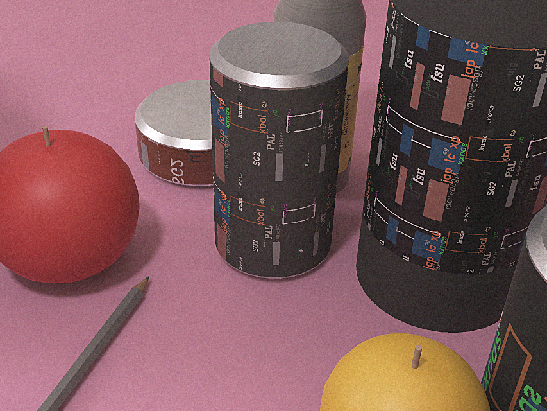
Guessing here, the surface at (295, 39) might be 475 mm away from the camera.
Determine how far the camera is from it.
353 mm.

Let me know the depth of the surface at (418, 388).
266 mm.

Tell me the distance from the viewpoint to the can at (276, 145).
341 mm.

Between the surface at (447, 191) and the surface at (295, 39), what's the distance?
104 mm.

